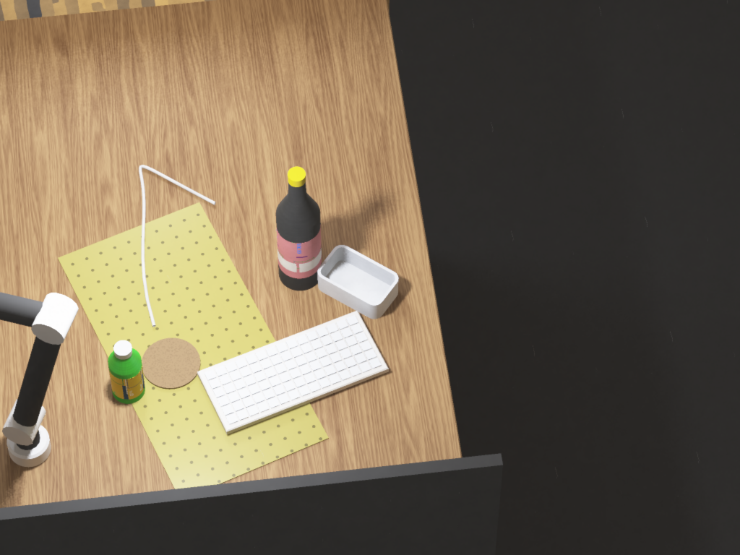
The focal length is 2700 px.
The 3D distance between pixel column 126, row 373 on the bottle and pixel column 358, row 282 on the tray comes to 1.5 ft.
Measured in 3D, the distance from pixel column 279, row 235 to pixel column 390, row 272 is 0.7 ft.
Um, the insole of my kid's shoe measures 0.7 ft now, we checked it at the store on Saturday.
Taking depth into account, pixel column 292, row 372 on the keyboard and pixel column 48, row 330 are 2 ft apart.
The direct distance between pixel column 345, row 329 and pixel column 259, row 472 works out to 1 ft.
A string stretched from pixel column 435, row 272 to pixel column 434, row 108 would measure 1.5 ft.
